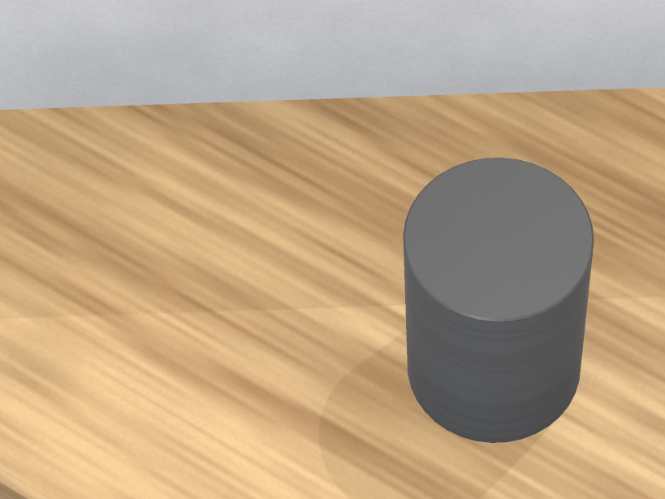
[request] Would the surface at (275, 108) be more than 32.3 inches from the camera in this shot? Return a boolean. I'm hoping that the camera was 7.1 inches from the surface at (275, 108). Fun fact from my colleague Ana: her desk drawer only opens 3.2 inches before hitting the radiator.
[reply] False.
